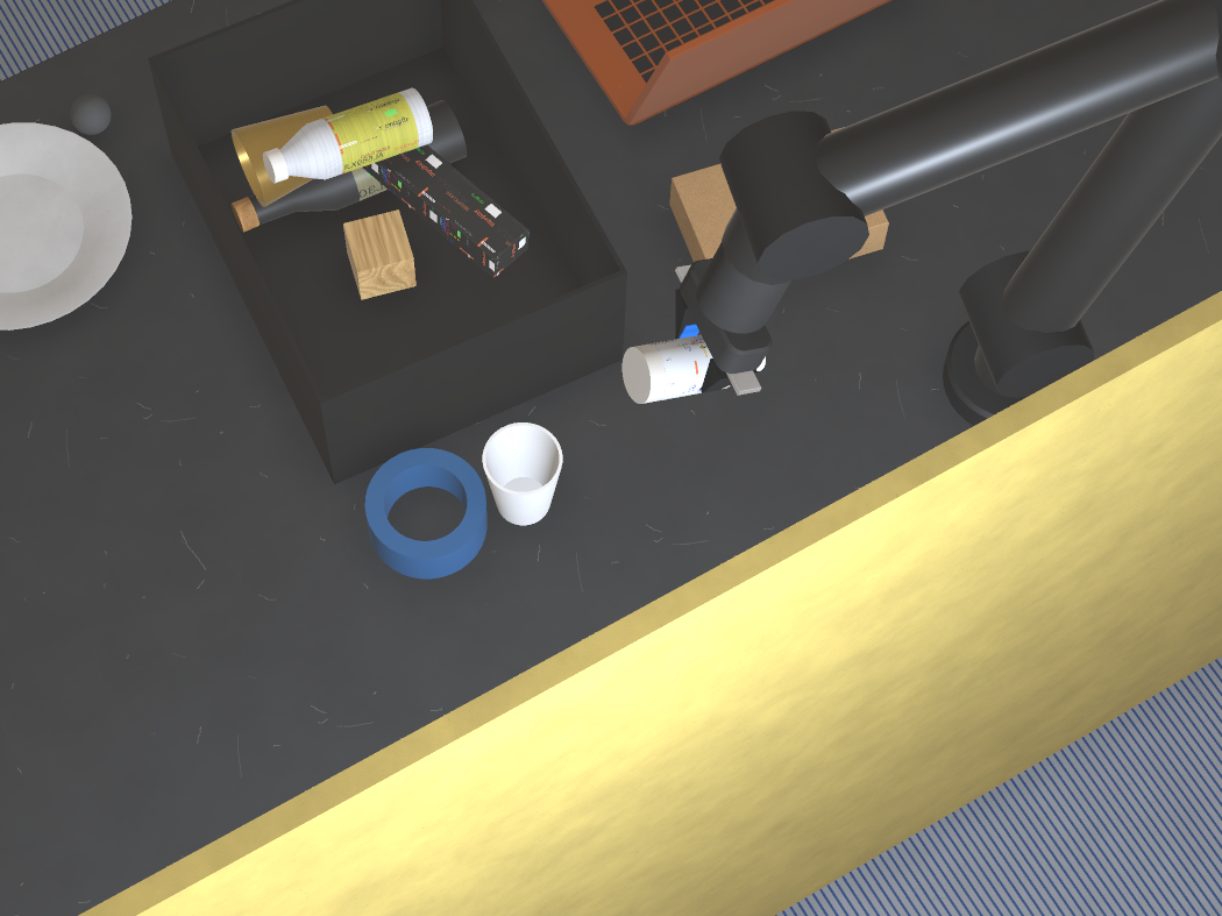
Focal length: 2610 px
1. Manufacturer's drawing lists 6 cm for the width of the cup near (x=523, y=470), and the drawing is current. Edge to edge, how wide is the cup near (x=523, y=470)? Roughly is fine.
6 cm
